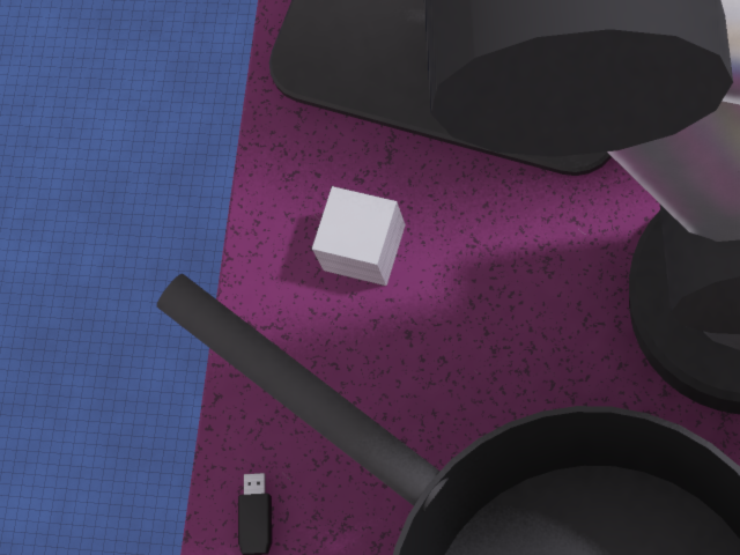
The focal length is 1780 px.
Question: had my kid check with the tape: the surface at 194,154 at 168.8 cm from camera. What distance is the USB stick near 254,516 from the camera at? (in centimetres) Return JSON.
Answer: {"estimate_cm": 92.4}

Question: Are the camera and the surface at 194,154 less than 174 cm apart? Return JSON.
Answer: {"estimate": true}

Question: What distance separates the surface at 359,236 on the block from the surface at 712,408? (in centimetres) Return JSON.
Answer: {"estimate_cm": 20.3}

